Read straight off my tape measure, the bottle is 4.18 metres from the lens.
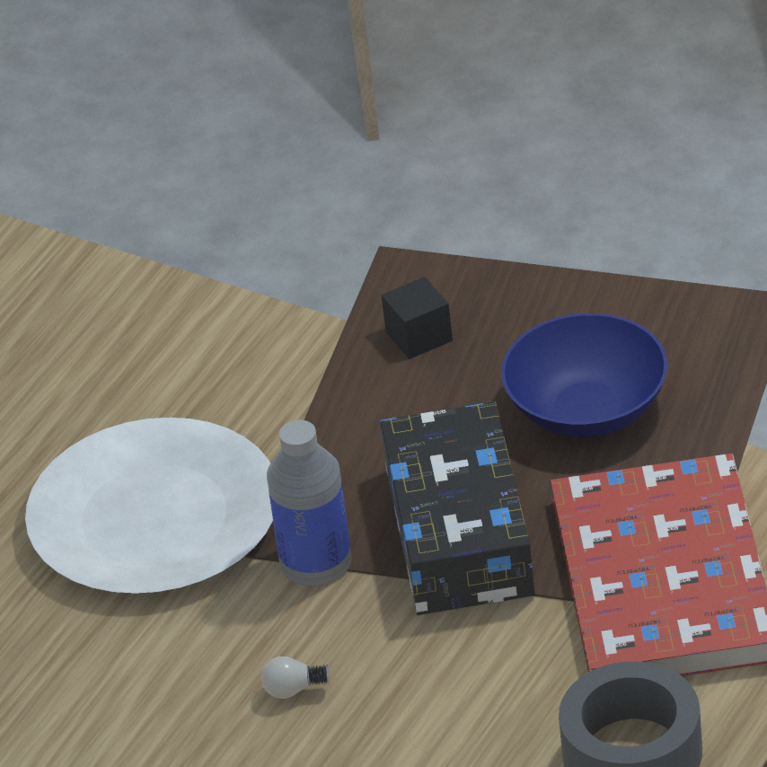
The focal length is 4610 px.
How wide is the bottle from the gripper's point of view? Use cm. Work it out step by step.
Depth = 418.0 cm (your figure)
Edges: (272, 507), (343, 497)
Size in the image = √((343 - 272)² + (507 - 497)²) = 72 px
Actual size = depth · size in the image / focal length = 418.0 · 72 / 4610 = 6.5 cm
